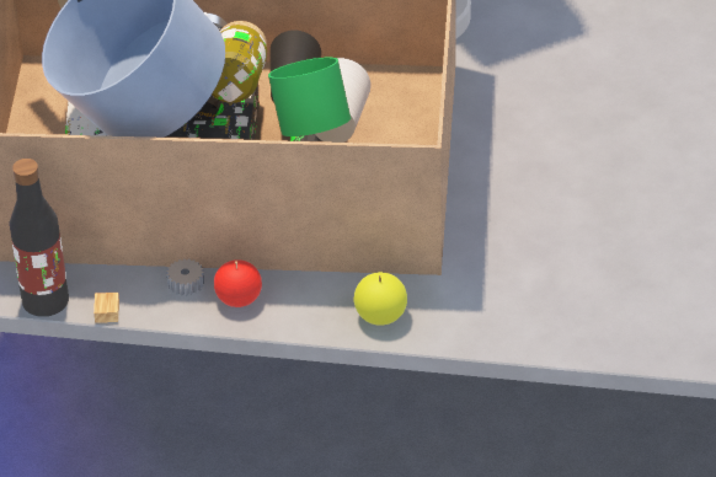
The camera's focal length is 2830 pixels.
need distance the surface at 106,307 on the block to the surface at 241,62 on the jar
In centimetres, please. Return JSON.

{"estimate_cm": 35}

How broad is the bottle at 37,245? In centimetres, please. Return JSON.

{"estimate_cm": 6}

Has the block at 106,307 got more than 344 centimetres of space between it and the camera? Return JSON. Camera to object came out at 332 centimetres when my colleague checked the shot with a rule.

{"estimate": false}

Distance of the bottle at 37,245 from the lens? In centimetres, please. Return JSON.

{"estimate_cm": 325}

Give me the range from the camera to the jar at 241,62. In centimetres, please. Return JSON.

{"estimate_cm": 333}

